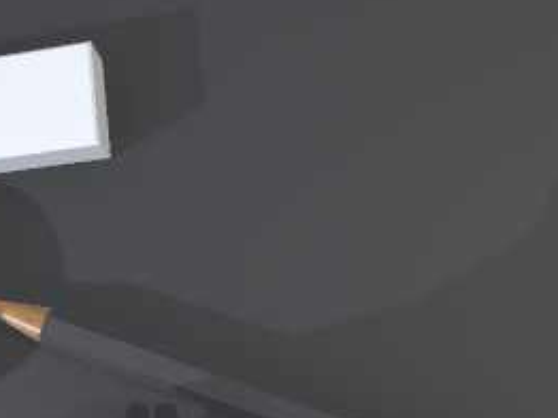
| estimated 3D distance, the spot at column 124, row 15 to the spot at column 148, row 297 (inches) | 2.6 |
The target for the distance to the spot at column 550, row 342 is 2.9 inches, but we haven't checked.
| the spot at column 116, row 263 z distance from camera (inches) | 5.8 |
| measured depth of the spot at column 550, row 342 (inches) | 5.8 |
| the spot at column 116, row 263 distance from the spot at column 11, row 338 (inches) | 1.2 |
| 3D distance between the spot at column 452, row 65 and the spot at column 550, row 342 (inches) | 2.4 |
